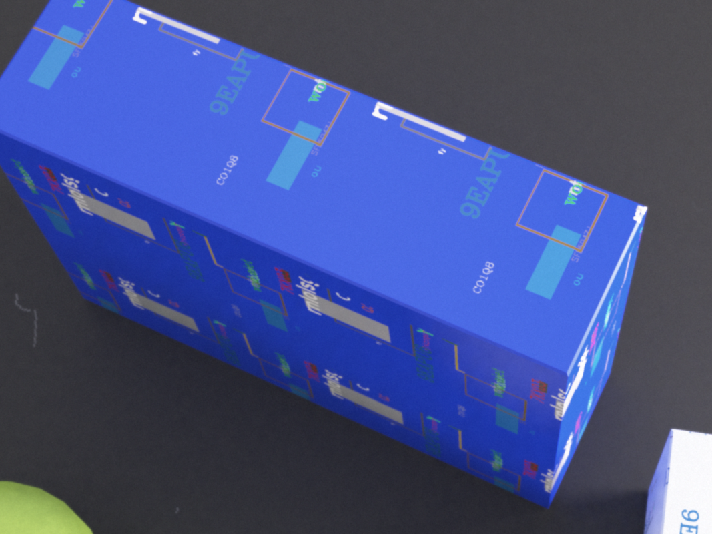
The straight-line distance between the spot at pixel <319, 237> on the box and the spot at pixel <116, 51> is 9.5 cm.
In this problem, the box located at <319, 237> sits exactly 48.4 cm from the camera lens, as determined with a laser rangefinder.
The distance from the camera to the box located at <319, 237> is 48.4 cm.
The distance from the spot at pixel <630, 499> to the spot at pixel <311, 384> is 13.1 cm.
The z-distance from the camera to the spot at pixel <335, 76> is 68.7 cm.
